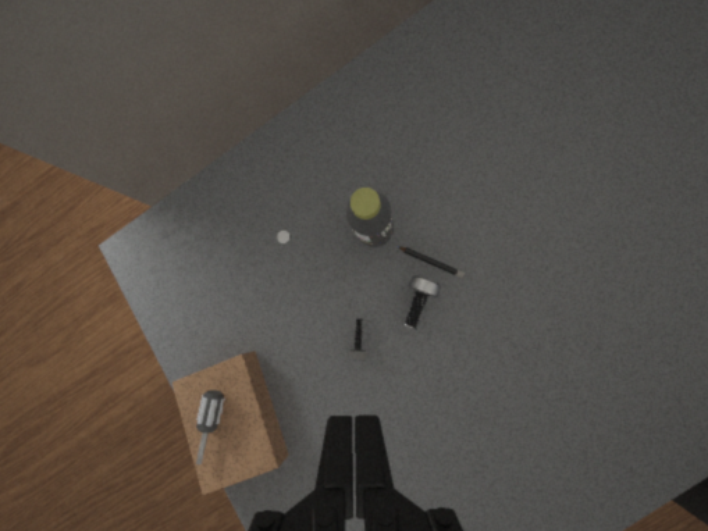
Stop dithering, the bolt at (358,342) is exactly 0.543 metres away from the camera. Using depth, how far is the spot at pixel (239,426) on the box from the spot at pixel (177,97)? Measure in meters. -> 0.681 metres
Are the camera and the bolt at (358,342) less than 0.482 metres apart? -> no
